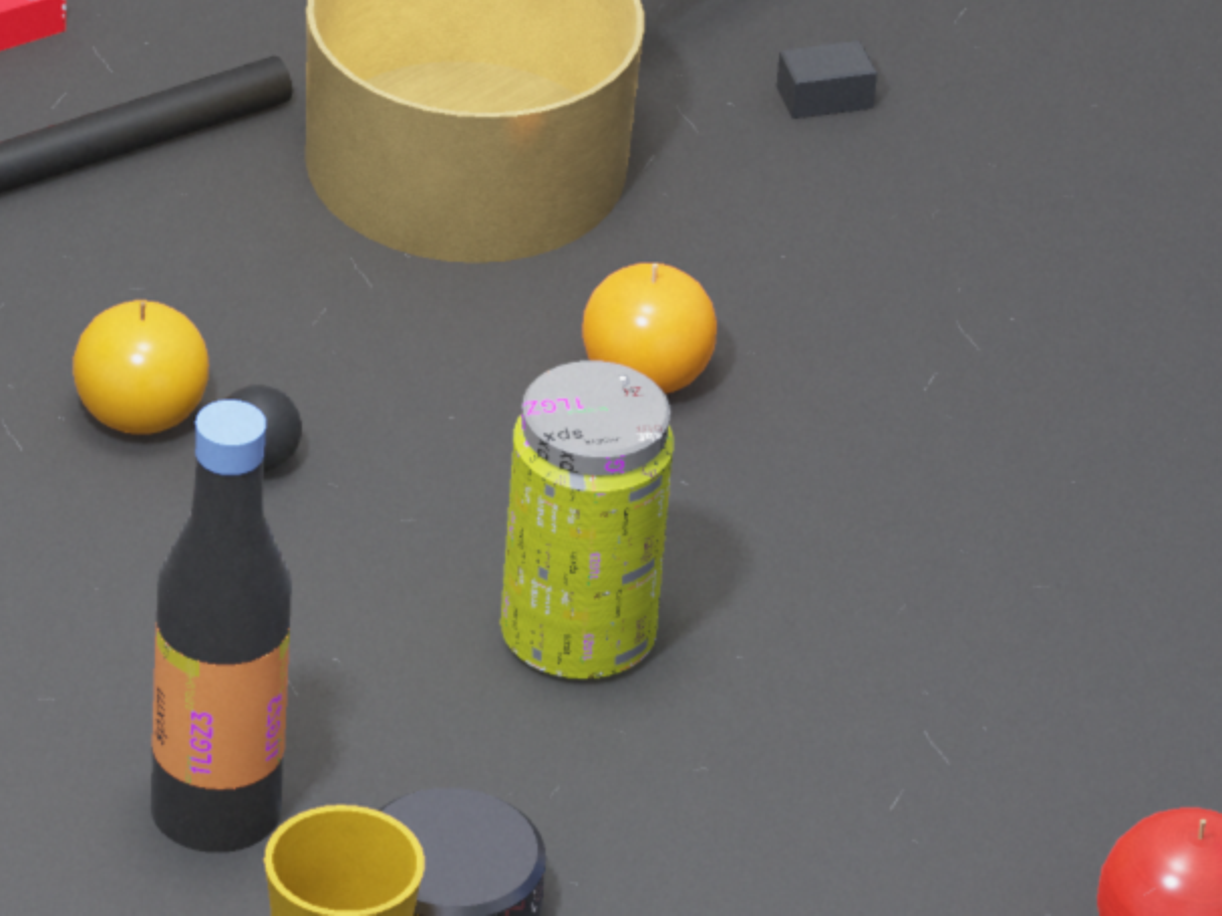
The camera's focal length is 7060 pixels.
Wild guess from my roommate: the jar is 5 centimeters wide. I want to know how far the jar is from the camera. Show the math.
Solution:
Real size ≈ 7.3 cm
Edge pixels: (508, 513), (664, 525)
Size in pixels = √((664 − 508)² + (525 − 513)²) = 156 px
Depth = focal length × real size / size in pixels = 7060 × 7.3 / 156 = 330.4 cm
